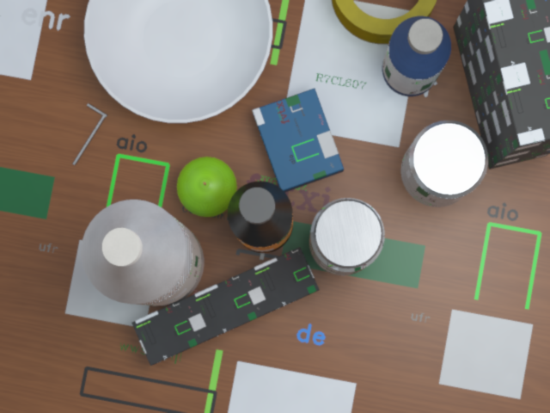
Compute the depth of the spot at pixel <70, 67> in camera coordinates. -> about 1383 millimeters
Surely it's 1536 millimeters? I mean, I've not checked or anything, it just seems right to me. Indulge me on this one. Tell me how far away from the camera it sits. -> about 1383 millimeters
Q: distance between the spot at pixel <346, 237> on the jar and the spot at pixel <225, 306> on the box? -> about 168 millimeters
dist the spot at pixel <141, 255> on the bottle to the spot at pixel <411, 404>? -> about 403 millimeters
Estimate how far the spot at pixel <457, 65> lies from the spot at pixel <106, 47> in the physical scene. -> about 359 millimeters
